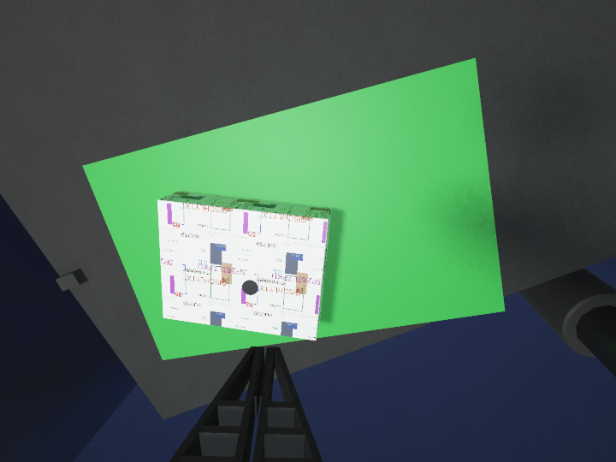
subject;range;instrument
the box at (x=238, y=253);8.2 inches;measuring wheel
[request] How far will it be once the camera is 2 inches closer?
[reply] Going by the figure you gave, it's 6.2 inches.
